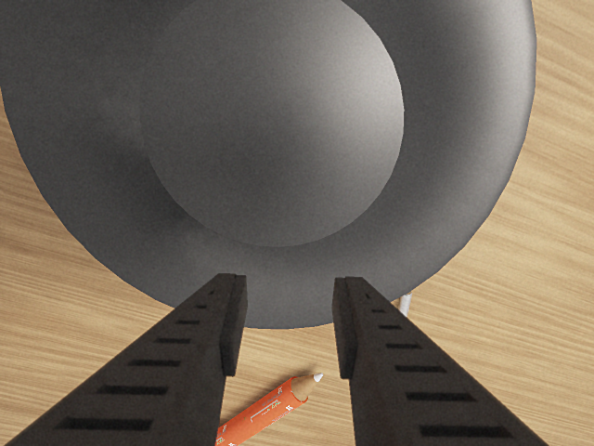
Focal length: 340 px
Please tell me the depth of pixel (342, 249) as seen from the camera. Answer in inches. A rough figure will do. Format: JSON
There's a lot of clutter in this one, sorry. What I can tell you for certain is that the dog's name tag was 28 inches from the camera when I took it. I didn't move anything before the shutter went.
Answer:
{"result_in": 6}
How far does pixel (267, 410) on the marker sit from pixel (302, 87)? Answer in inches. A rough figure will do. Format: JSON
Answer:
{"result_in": 7}
